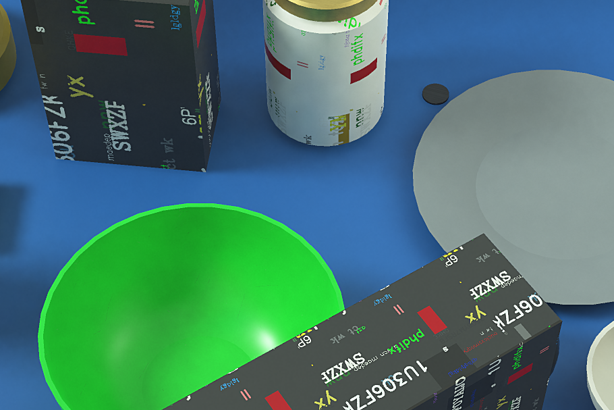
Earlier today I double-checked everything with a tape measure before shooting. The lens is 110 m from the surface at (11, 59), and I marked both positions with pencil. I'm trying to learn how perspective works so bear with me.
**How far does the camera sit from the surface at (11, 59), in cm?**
Roughly 107.1 cm. The 110 m figure must have the wrong number or unit.

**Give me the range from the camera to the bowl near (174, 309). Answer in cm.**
94.3 cm.

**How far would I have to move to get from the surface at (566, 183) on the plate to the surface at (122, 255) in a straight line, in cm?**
30.8 cm.

